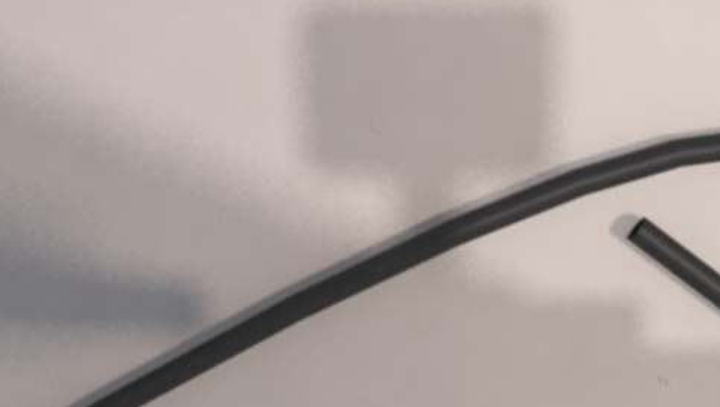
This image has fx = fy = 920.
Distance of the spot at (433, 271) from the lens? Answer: Around 0.217 meters
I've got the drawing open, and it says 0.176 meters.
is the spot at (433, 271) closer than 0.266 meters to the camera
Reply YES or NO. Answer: YES
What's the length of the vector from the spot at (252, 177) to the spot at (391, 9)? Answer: Around 0.041 meters
